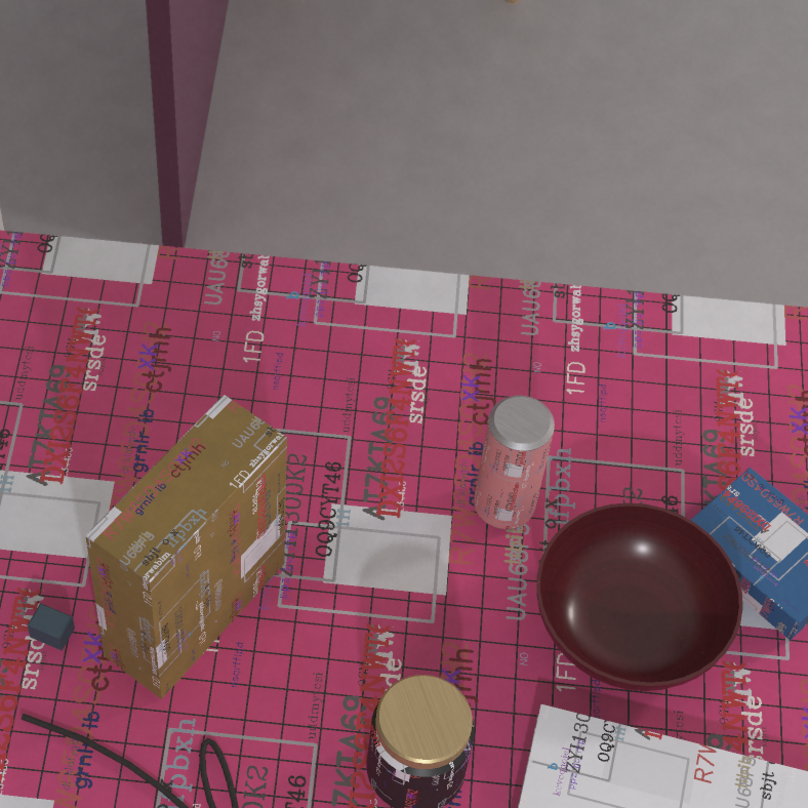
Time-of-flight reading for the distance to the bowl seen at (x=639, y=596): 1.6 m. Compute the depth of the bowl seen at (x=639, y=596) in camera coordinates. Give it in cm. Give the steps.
Distance from the camera ≈ 160.0 cm (given)
There's nothing to calculate: the depth is 160.0 cm.
